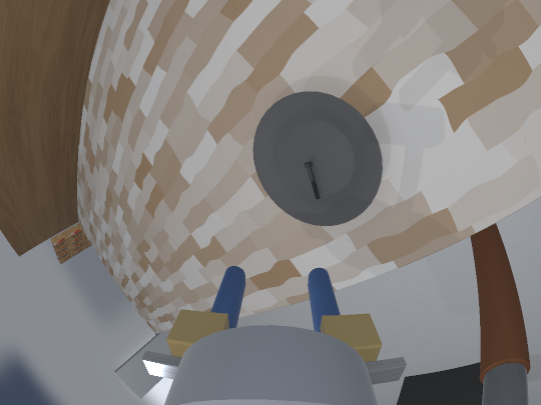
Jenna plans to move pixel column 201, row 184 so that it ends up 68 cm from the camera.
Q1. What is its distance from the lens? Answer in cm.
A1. approx. 42.4 cm

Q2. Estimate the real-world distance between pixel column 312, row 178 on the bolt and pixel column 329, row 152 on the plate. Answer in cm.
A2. approx. 3.6 cm

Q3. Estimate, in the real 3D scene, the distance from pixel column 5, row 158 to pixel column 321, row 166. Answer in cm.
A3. approx. 84.3 cm

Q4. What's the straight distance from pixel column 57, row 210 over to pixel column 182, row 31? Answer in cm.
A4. approx. 106.3 cm

